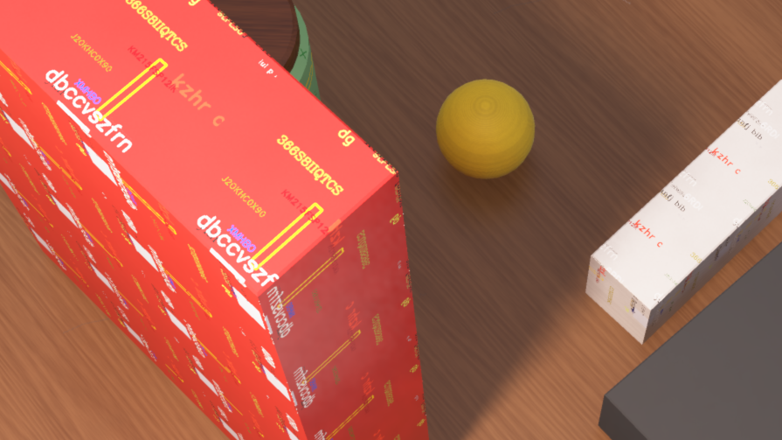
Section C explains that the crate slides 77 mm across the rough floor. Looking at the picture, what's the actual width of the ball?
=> 47 mm
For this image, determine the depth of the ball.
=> 781 mm
